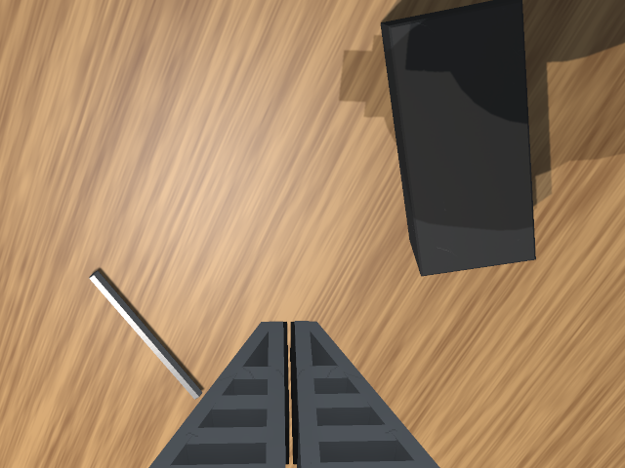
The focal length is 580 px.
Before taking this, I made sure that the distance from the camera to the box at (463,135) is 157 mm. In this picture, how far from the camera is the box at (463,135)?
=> I'll go with the given 157 mm.
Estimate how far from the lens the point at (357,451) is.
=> 69 mm.
